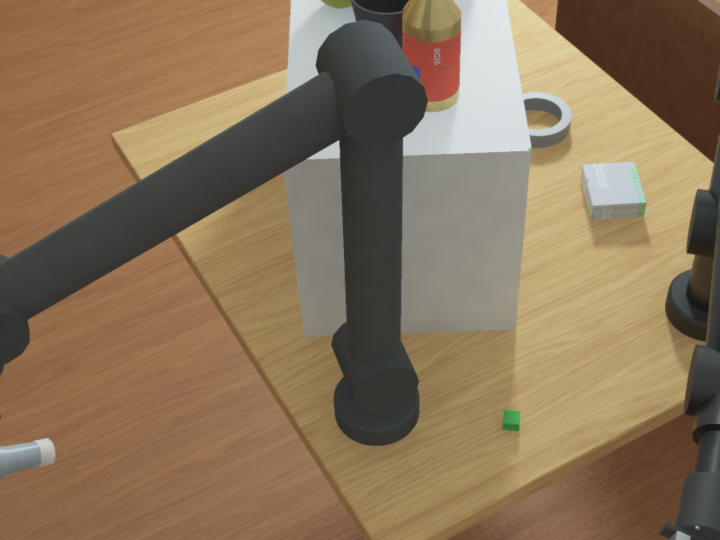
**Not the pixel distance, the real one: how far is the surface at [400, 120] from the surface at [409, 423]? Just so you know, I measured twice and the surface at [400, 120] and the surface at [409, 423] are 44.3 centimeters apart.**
44.3 centimeters

